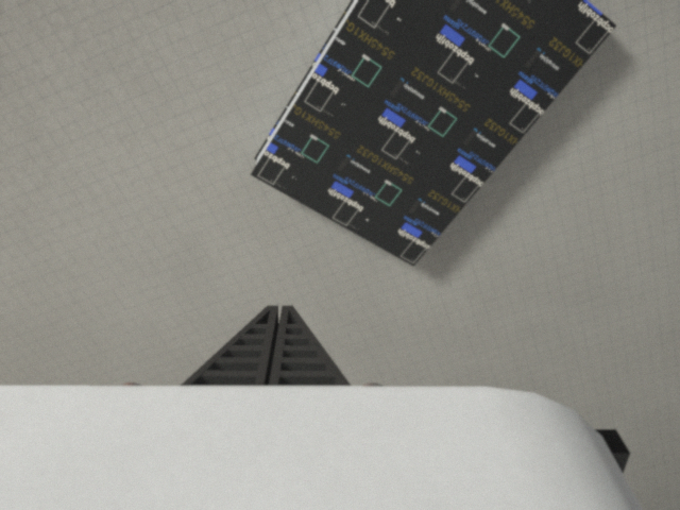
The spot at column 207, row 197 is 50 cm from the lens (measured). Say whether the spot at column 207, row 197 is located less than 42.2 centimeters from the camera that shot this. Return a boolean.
false

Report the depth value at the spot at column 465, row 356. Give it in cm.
roughly 60.7 centimeters

